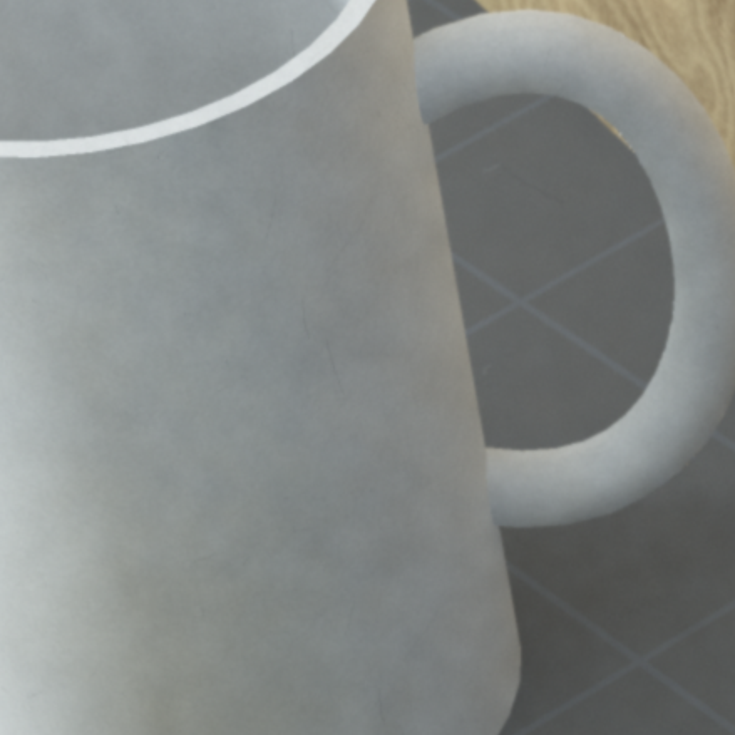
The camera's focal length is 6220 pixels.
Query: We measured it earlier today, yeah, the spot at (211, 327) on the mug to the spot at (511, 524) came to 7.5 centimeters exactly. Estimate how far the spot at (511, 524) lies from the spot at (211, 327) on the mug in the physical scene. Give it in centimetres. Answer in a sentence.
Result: It's 7.5 centimeters, as stated.
